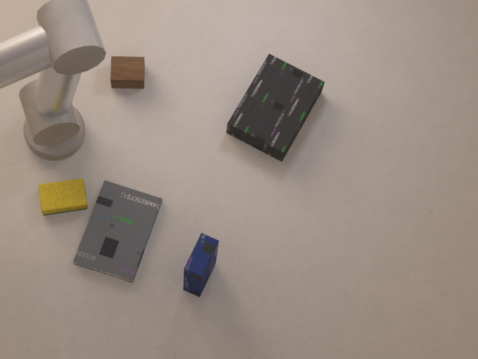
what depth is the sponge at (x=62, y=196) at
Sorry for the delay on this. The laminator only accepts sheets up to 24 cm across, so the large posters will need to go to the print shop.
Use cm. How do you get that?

Real size ~ 7.2 cm
Edge pixels: (60, 181), (65, 212)
Size in the image = sqrt((65 - 60)**2 + (212 - 181)**2) = 31 px
Focal length ~ 1040 px
Distance from the camera = focal length * real size / size in the image = 1040 * 7.2 / 31 = 241.5 cm
